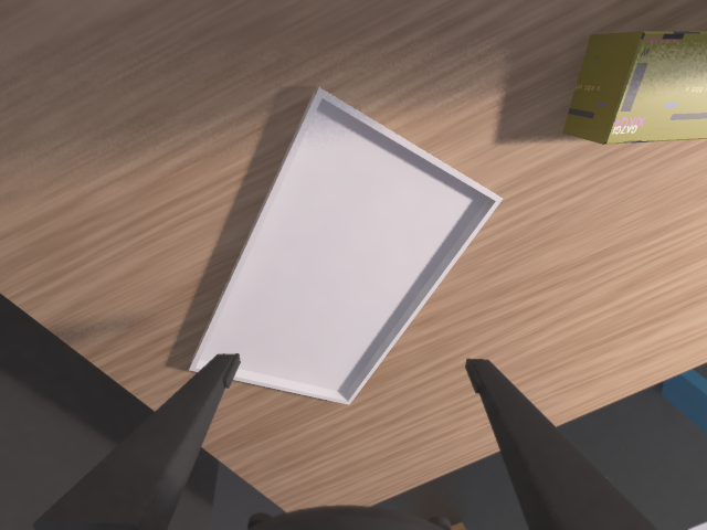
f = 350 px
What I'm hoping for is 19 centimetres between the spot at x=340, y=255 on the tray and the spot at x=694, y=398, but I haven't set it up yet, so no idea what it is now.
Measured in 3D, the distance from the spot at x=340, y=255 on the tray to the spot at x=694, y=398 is 215.4 centimetres.
